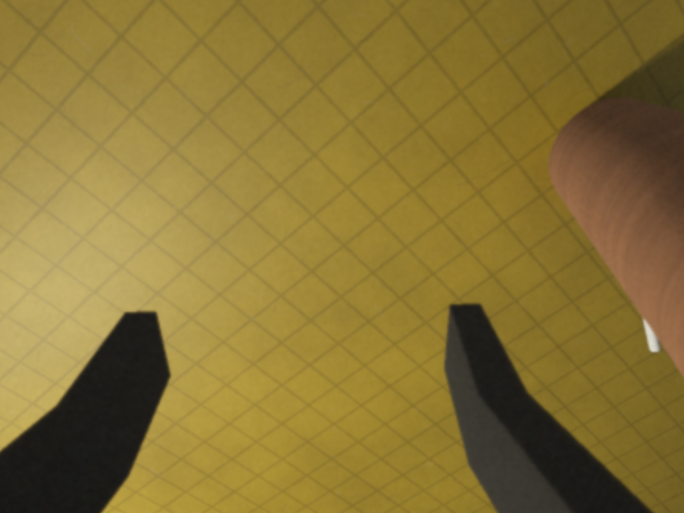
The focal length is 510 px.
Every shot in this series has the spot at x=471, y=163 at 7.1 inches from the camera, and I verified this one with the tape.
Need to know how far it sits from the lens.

7.1 inches

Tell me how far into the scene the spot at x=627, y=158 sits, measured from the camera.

5.3 inches

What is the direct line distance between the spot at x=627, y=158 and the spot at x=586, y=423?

6.5 inches

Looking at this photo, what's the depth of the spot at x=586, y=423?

9.9 inches

